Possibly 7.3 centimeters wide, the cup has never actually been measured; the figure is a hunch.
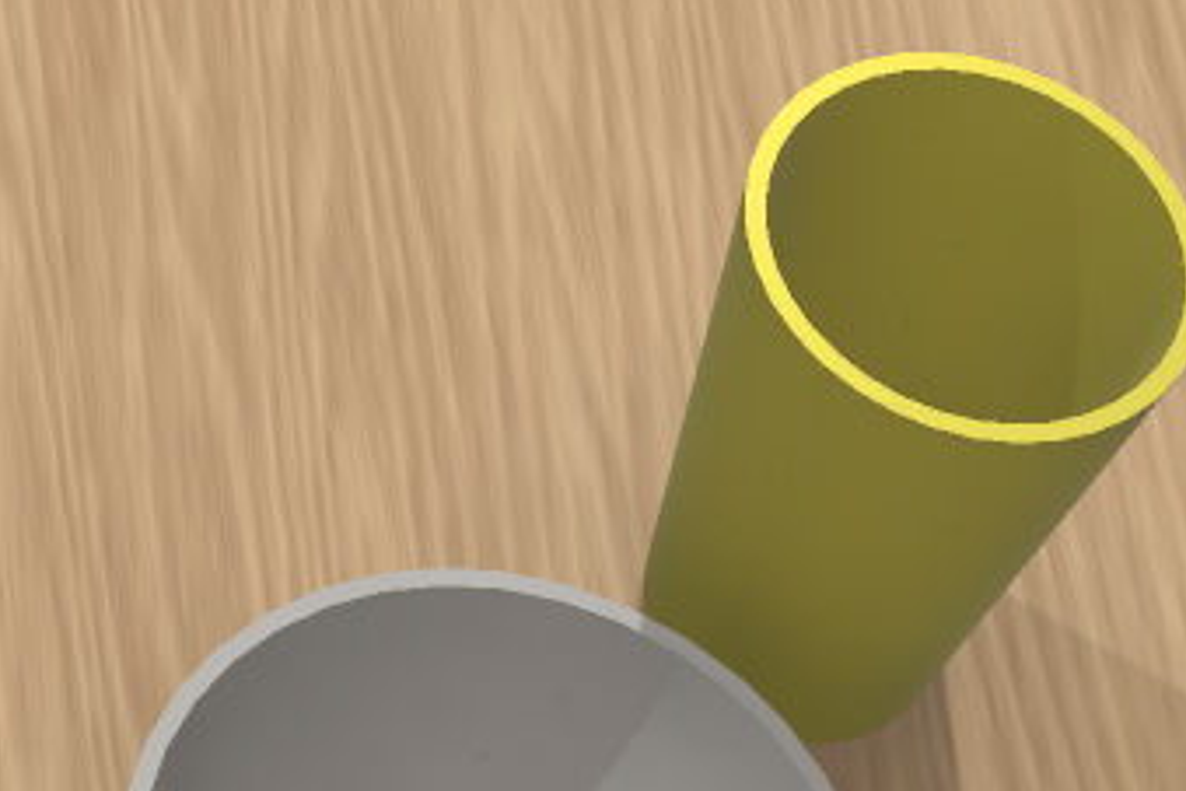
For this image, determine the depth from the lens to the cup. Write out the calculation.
True span ≈ 6.1 cm
Edges: (730, 246), (1064, 516)
Span in the image = sqrt((1064 - 730)^2 + (516 - 246)^2) = 429 px
Focal length ≈ 5800 px
Depth = focal length * true span / span in the image = 5800 * 6.1 / 429 = 82.5 cm
